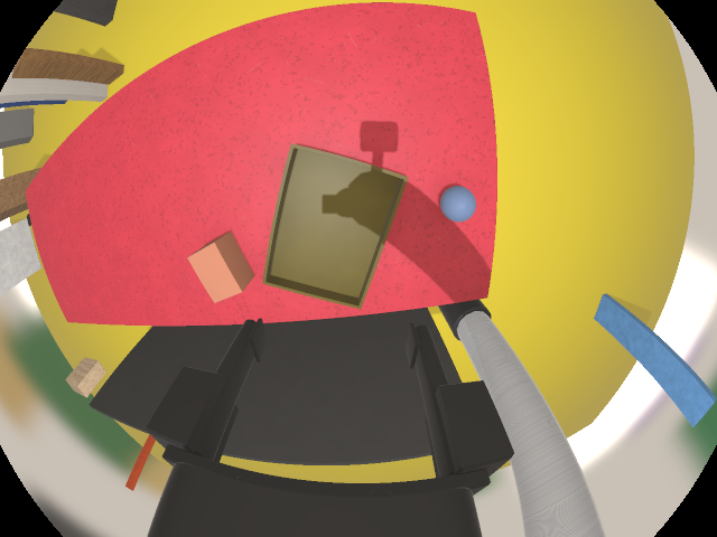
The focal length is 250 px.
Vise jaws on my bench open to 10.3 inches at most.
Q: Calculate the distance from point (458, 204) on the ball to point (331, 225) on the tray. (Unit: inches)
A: Approximately 7.8 inches.
